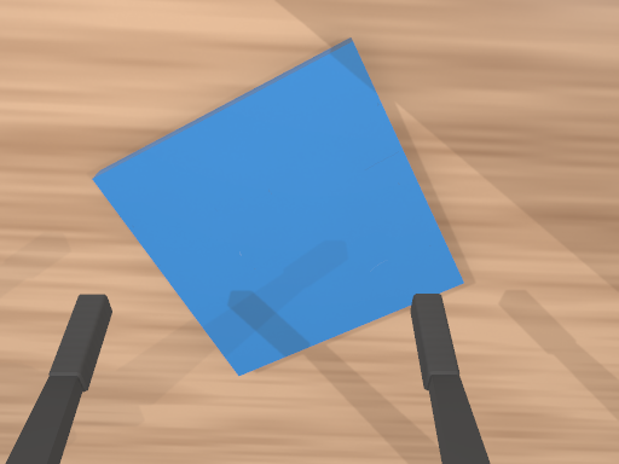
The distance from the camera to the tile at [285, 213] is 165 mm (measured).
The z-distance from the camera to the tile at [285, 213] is 165 mm.
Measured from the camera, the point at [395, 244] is 170 mm away.
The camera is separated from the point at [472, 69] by 153 mm.
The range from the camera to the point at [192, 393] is 205 mm.
